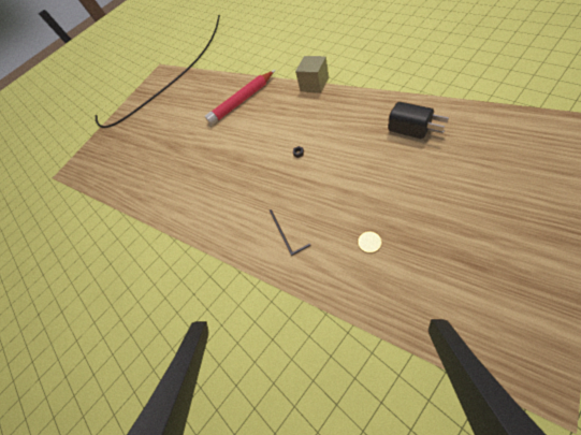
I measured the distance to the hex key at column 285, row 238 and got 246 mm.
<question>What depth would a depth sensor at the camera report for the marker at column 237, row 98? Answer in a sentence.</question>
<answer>The range from the camera to the marker at column 237, row 98 is 342 mm.</answer>
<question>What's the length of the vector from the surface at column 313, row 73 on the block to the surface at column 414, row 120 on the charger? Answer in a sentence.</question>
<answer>A straight line from the surface at column 313, row 73 on the block to the surface at column 414, row 120 on the charger would be 125 mm long.</answer>
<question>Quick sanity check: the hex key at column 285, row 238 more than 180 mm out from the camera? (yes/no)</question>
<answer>yes</answer>
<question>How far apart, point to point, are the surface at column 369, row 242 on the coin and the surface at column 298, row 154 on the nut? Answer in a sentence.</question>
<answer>Taking depth into account, the surface at column 369, row 242 on the coin and the surface at column 298, row 154 on the nut are 115 mm apart.</answer>
